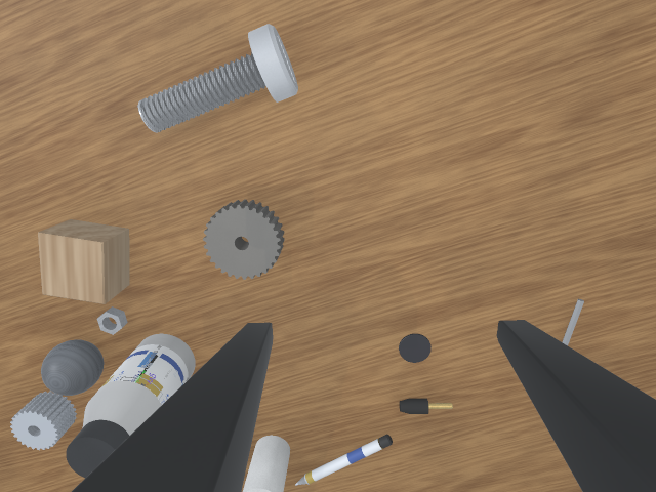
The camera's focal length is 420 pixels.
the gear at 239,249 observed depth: 267 mm
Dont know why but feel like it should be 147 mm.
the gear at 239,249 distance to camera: 267 mm
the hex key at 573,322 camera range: 286 mm
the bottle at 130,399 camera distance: 246 mm
